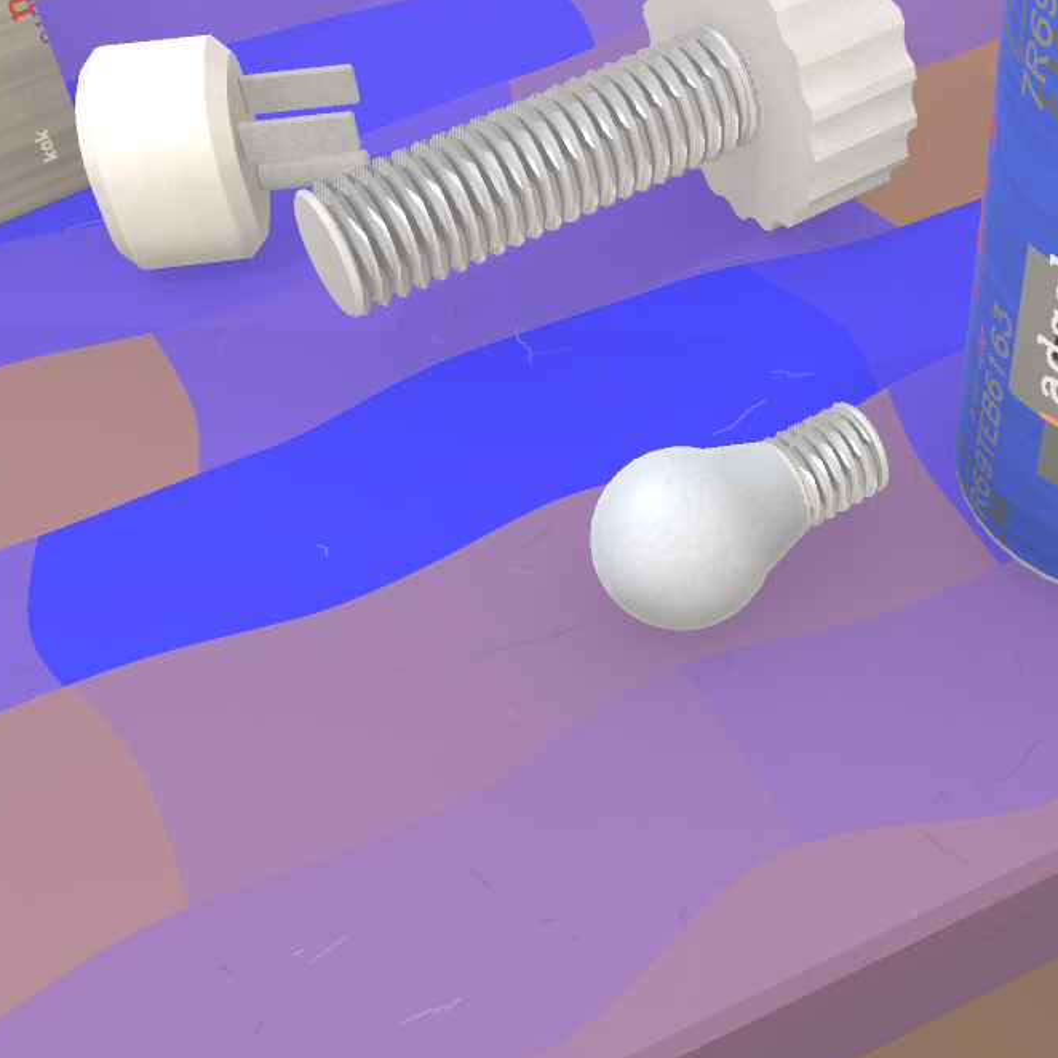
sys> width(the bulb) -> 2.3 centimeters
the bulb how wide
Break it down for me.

Real size = 2.3 cm (as stated)
There's nothing to calculate: the width is 2.3 cm.
